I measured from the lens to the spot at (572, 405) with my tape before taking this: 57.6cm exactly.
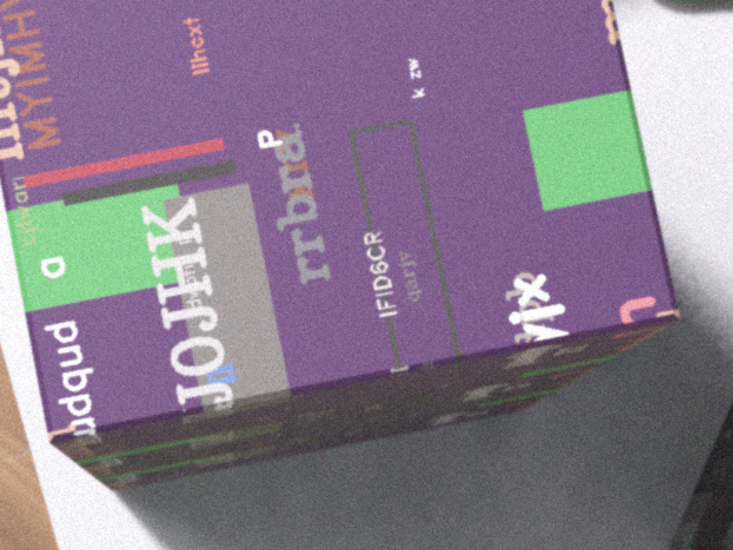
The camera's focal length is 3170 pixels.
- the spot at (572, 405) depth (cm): 57.6
